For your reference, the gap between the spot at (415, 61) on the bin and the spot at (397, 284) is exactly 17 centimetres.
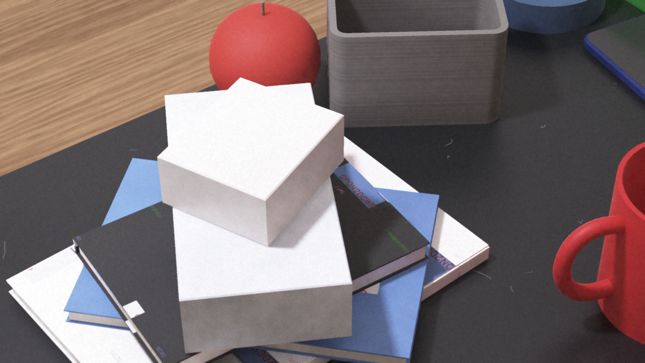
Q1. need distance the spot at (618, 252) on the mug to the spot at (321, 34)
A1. It comes to 180.8 centimetres.

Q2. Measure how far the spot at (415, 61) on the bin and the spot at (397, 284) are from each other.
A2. The stated value is 17 centimetres.

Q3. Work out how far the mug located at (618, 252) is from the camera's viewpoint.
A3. It's 71.3 centimetres away.

